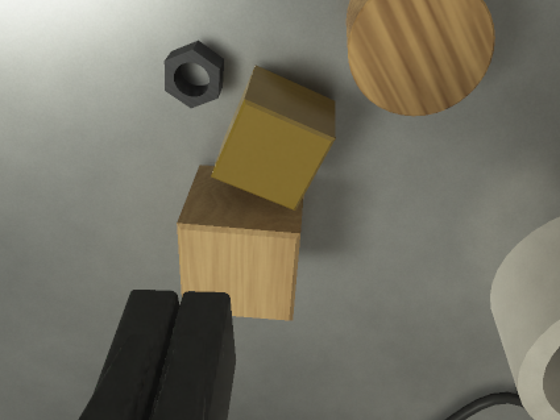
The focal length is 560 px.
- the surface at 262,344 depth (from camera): 11.4 in
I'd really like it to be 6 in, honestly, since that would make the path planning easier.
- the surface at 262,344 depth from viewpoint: 11.4 in
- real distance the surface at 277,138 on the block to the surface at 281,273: 2 in
